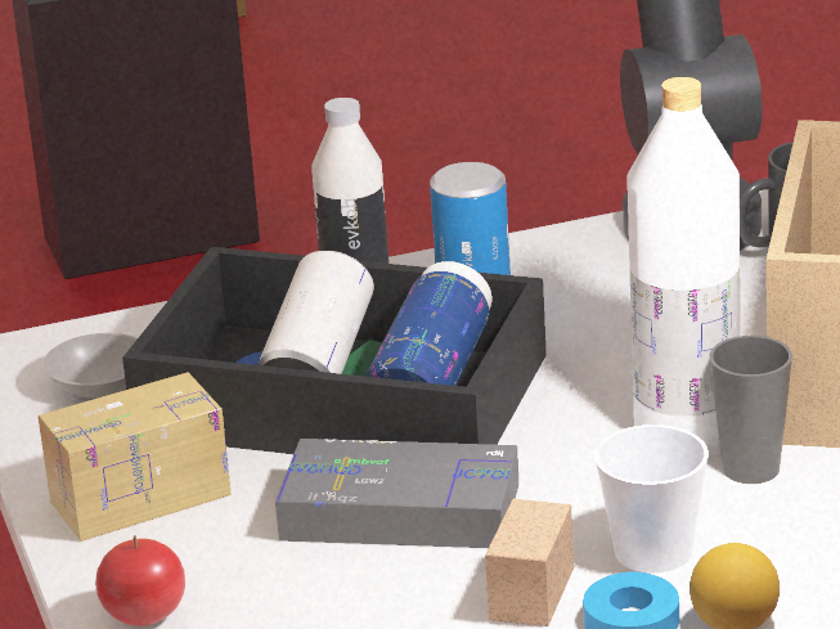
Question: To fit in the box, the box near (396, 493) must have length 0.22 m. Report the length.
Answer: 0.18 m

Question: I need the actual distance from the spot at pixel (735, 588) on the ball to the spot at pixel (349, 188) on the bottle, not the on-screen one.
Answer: 0.62 m

